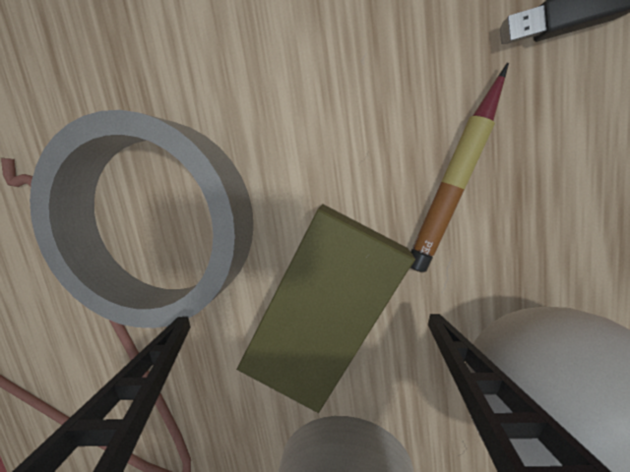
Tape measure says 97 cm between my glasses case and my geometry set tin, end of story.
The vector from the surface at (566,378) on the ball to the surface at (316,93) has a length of 13 cm.
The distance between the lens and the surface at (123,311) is 14 cm.
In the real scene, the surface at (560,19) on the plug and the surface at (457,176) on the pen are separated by 6 cm, point to point.
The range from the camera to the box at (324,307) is 13 cm.
